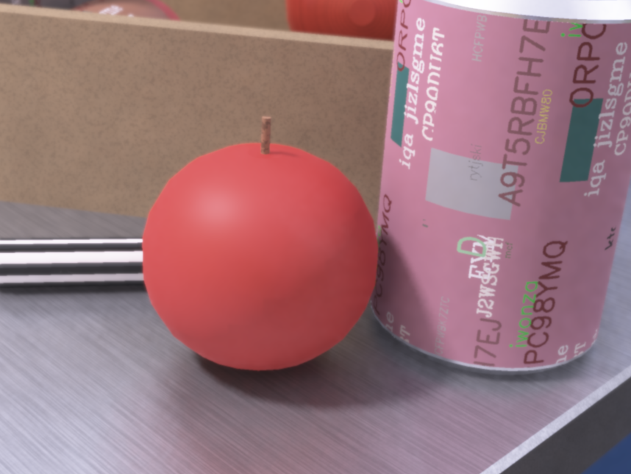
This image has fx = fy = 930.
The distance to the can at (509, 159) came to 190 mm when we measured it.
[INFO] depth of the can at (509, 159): 190 mm
